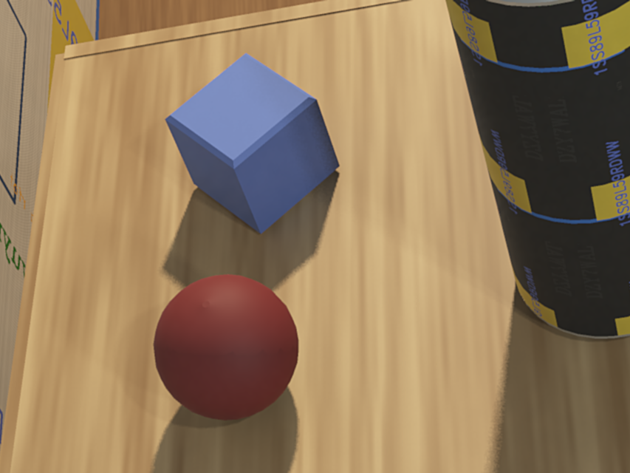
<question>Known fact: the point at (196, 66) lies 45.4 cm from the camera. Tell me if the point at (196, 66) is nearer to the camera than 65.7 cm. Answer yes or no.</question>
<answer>yes</answer>
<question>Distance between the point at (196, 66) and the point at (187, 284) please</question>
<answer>7.1 cm</answer>
